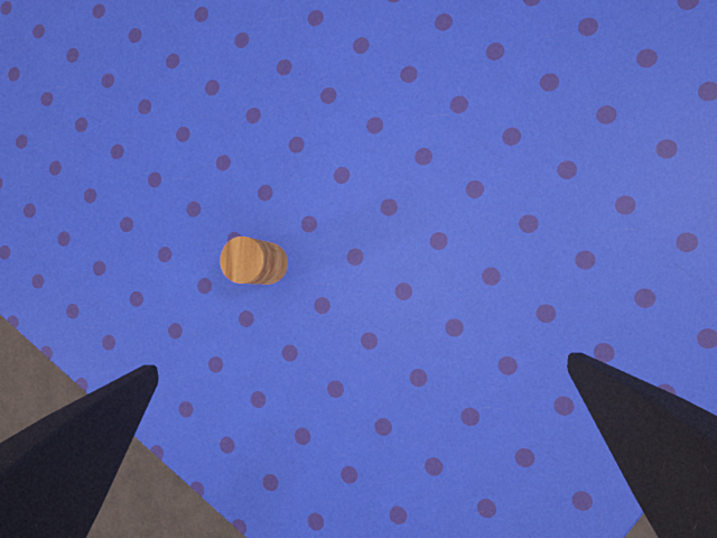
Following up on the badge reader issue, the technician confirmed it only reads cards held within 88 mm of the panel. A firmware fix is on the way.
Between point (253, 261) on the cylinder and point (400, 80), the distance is 185 mm.
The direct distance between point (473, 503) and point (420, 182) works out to 246 mm.
